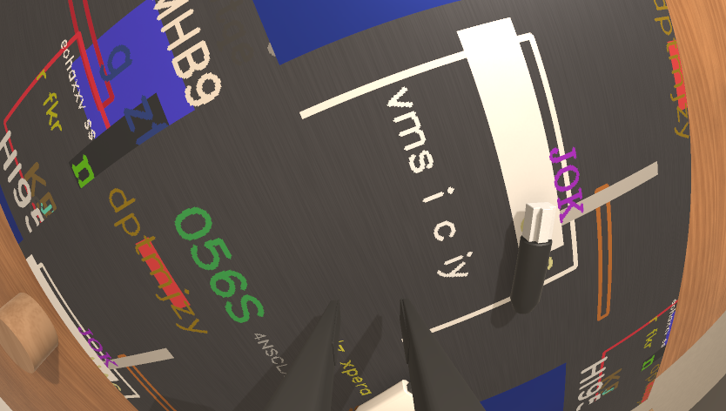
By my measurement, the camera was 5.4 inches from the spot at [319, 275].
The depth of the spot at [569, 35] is 4.2 inches.
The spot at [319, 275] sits 5.4 inches from the camera.
